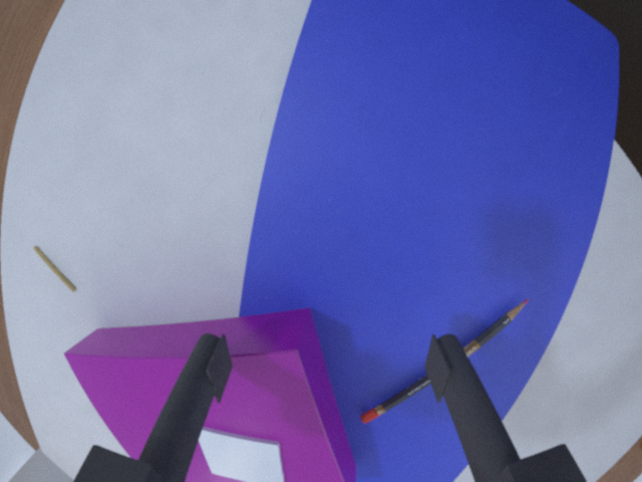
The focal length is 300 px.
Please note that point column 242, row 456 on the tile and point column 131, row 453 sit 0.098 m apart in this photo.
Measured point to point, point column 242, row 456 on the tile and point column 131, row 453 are 0.098 m apart.
